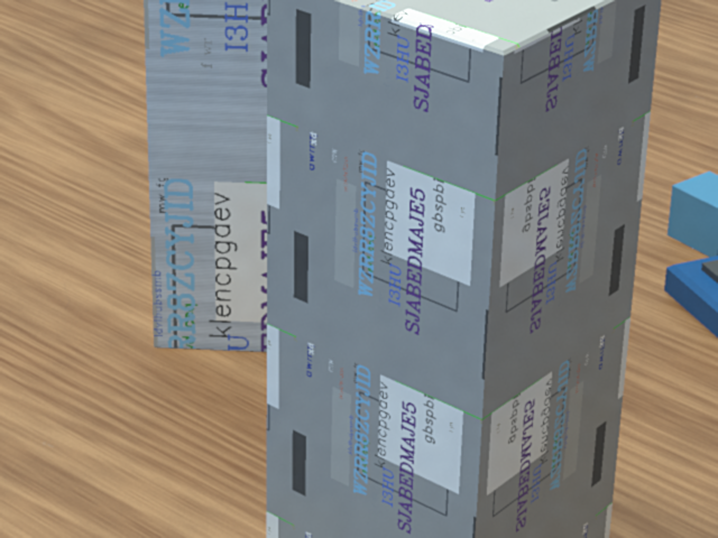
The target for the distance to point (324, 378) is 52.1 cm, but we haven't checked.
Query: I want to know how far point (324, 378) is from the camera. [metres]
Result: 0.584 m
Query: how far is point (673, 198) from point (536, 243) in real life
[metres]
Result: 0.315 m
